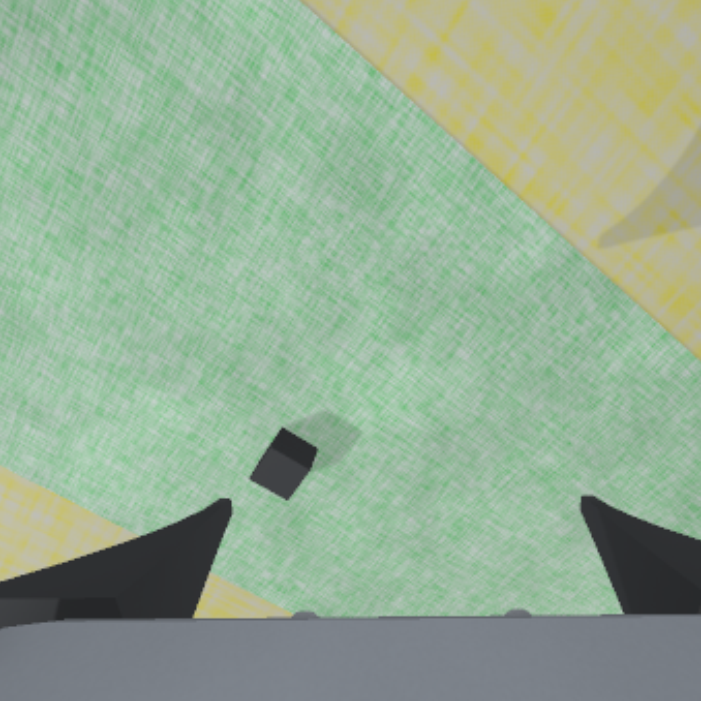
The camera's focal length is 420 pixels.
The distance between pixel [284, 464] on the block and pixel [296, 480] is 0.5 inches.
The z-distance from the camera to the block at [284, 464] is 9.6 inches.
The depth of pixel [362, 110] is 8.6 inches.
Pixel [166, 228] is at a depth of 9.6 inches.
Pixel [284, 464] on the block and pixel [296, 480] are 0.5 inches apart.
